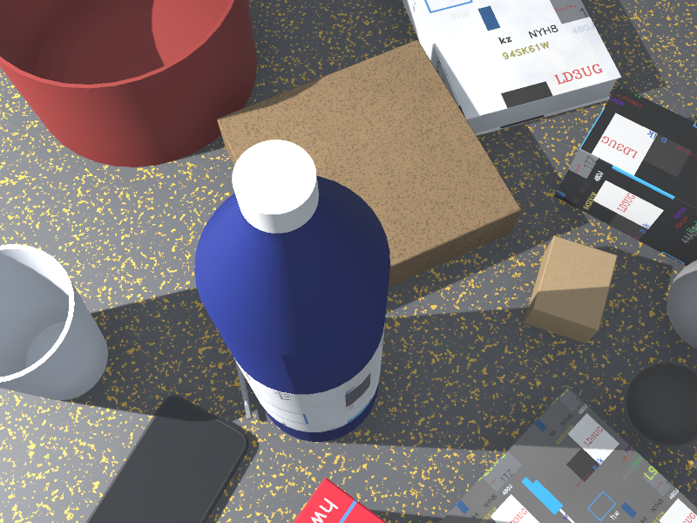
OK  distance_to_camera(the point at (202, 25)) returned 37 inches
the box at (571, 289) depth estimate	30 inches
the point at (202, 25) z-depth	37 inches
